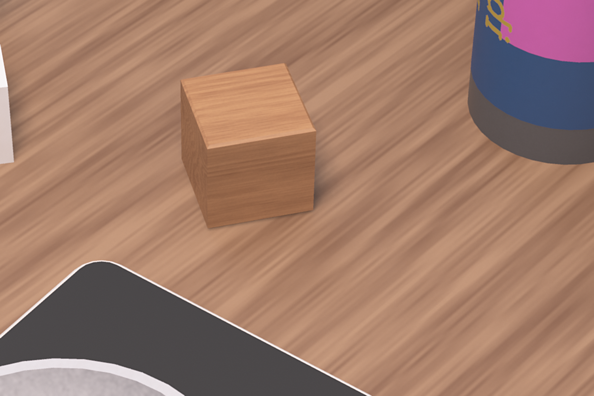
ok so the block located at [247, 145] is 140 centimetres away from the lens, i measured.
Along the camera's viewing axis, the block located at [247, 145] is 140 centimetres out.
